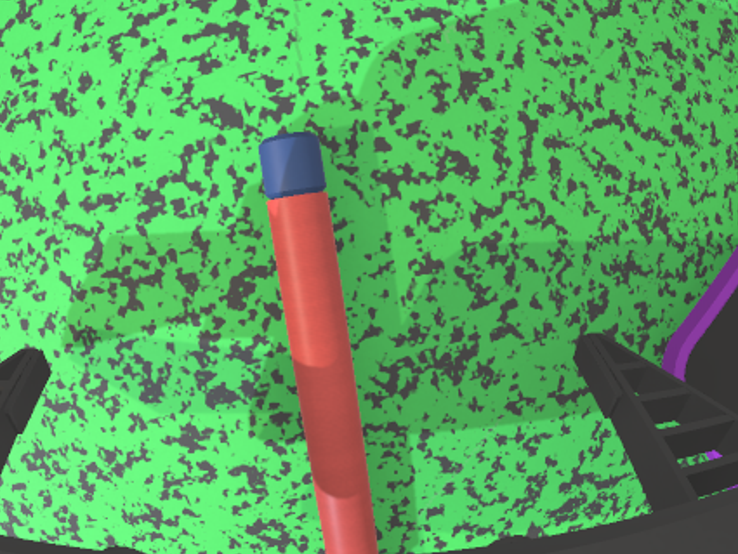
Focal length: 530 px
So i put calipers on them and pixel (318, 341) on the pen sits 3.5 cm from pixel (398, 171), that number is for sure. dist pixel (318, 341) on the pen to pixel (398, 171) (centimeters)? 3.5
